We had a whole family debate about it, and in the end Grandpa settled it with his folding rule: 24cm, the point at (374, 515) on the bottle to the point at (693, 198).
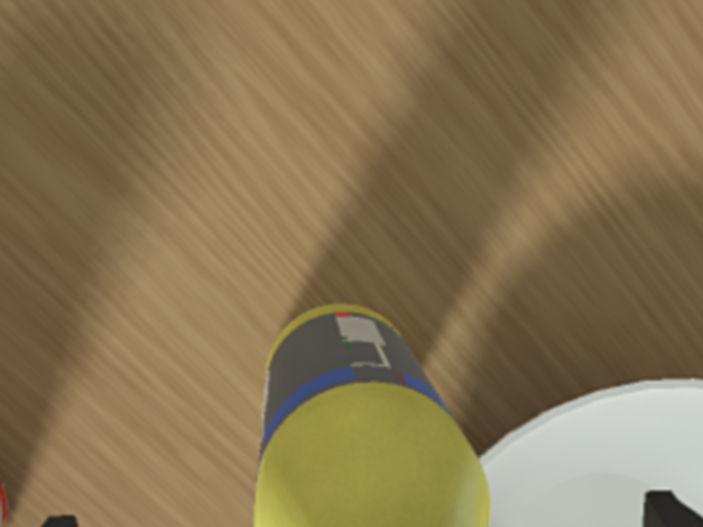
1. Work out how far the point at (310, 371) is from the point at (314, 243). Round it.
approx. 9cm
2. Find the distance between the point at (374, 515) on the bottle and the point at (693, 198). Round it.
24cm
